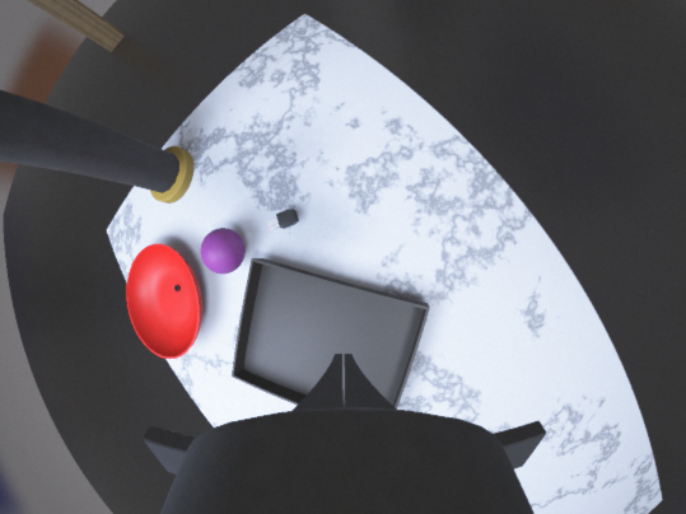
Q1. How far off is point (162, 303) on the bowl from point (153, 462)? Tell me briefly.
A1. About 2027 mm apart.

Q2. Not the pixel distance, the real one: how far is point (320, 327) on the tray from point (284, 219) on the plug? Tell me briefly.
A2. About 133 mm, straight-line.

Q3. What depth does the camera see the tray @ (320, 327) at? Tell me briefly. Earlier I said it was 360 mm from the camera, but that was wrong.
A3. The depth is 329 mm.

